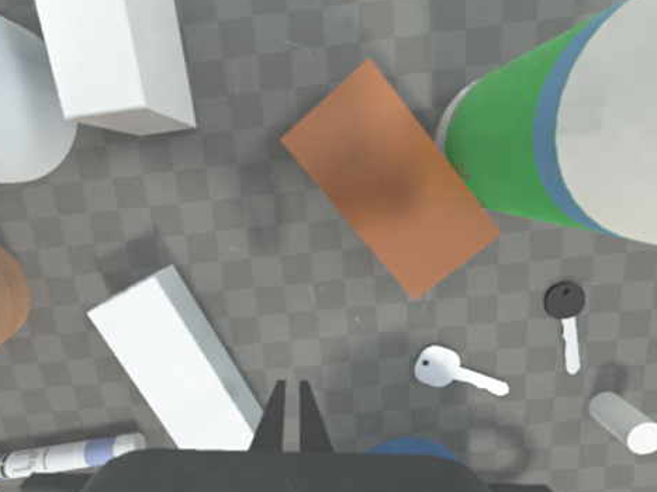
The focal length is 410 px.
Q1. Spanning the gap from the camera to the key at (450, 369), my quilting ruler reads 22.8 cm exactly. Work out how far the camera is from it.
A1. 22.8 cm

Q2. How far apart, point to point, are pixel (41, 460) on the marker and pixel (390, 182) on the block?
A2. 24.5 cm

